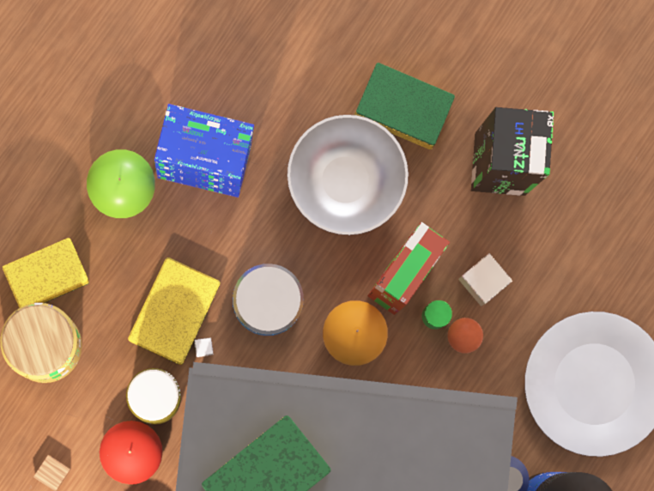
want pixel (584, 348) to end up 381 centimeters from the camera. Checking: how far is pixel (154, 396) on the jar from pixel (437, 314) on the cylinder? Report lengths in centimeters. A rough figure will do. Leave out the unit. 36
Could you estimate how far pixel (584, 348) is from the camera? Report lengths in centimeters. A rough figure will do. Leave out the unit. 273
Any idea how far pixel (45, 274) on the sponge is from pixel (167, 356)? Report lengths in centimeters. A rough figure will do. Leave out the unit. 18
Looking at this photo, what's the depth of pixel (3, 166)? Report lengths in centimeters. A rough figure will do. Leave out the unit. 272
